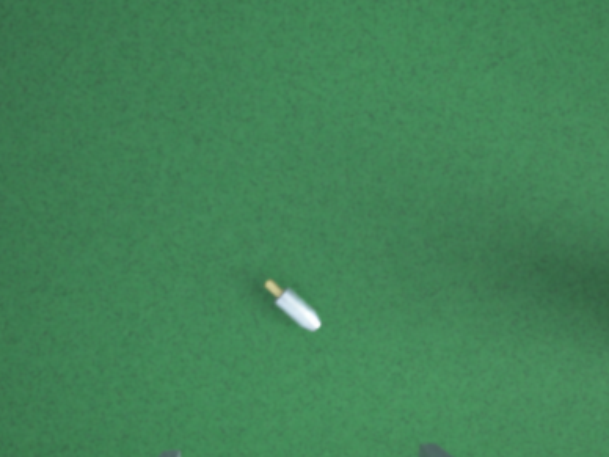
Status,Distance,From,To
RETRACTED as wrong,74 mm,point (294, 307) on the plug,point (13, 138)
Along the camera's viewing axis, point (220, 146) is 205 mm out.
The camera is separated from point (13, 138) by 187 mm.
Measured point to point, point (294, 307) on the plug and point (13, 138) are 181 mm apart.
